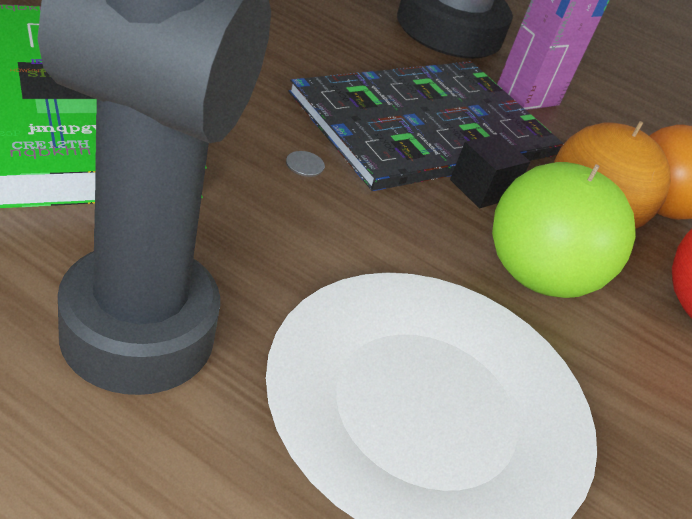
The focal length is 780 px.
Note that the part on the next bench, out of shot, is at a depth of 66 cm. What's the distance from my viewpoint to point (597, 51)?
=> 77 cm
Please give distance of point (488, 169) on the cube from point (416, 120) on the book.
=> 9 cm
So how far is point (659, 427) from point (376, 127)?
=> 27 cm
